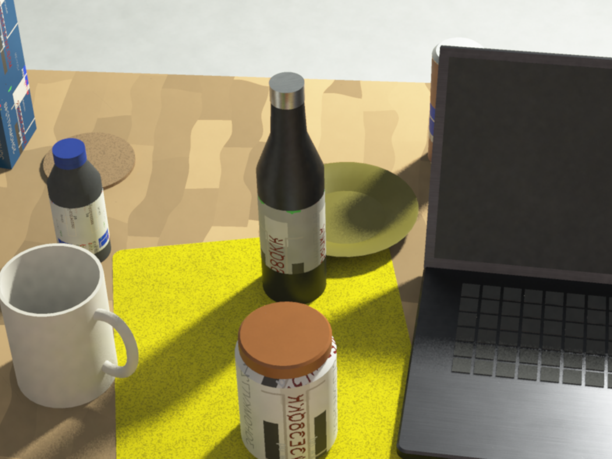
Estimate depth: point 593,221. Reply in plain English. About 53.3 in.
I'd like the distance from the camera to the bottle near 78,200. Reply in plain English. Roughly 53.8 in from the viewpoint.
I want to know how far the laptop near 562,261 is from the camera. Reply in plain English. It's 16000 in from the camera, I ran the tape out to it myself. That 16000 in doesn't fit this picture. I'd estimate 53.9 in.
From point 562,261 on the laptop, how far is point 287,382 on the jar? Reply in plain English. My estimate is 13.3 in.
